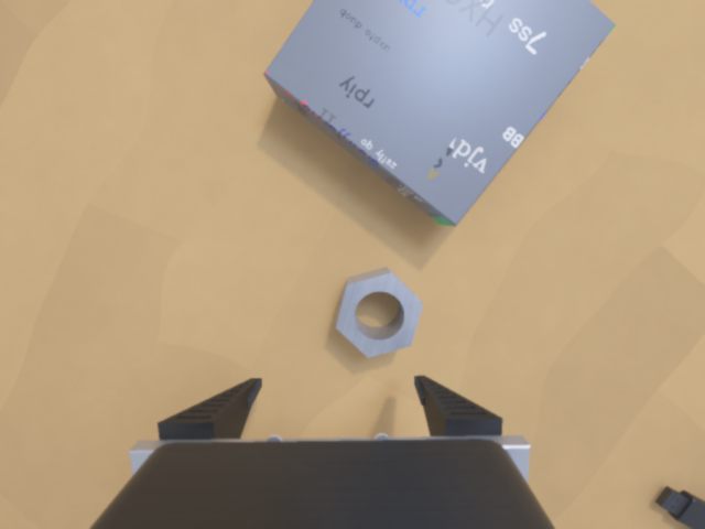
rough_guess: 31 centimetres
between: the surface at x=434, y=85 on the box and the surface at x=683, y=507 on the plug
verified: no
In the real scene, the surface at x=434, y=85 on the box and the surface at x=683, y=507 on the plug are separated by 27 centimetres, point to point.
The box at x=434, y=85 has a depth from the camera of 15 centimetres.
